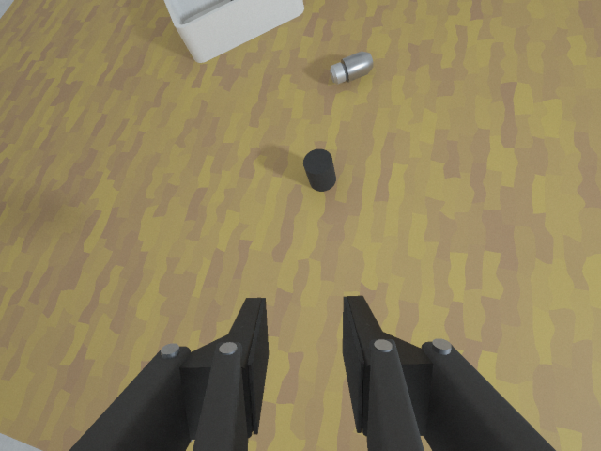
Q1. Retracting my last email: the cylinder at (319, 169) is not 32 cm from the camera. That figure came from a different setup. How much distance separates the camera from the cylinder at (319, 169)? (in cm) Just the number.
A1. 27.4

